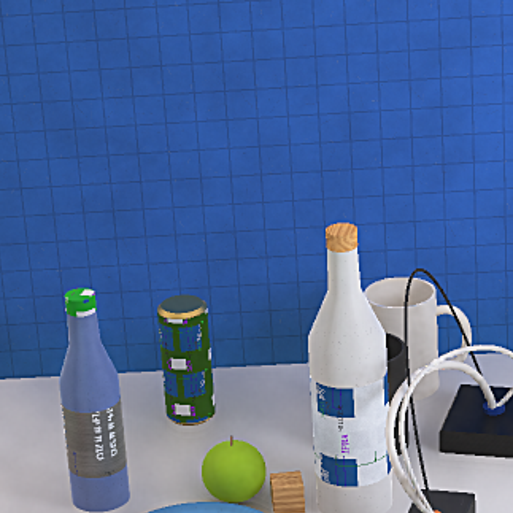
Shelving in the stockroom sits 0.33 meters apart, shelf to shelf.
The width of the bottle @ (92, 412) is 0.06 meters.
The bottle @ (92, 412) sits 2.6 meters from the camera.
